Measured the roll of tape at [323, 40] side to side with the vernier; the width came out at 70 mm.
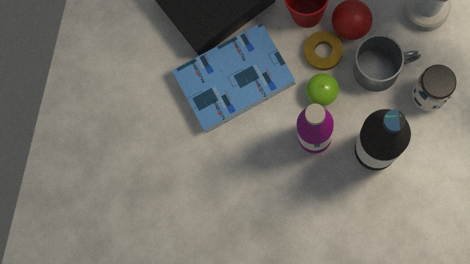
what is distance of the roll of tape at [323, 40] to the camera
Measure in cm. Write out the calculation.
Physical span ≈ 7.0 cm (from the question)
Opposite edges: (304, 50), (342, 50)
Span in the image = 342 − 304 = 38 px
Focal length ≈ 690 px
Depth = focal length × physical span ÷ span in the image = 690 × 7.0 ÷ 38 = 127.1 cm
